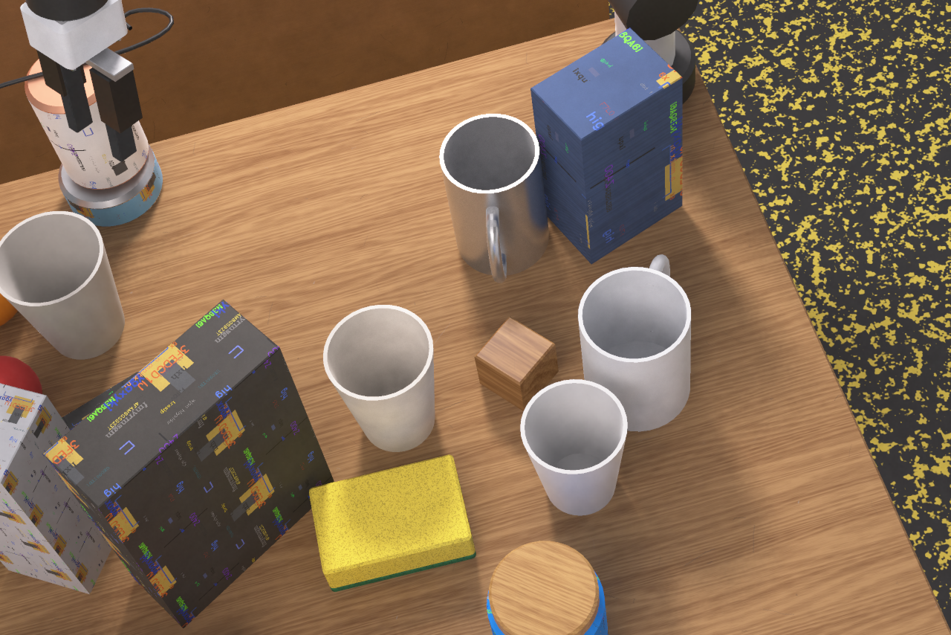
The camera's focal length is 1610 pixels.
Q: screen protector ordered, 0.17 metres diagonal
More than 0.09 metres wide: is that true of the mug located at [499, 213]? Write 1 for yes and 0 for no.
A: 0
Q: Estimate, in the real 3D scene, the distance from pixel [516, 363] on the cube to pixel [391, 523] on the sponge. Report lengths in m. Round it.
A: 0.16 metres
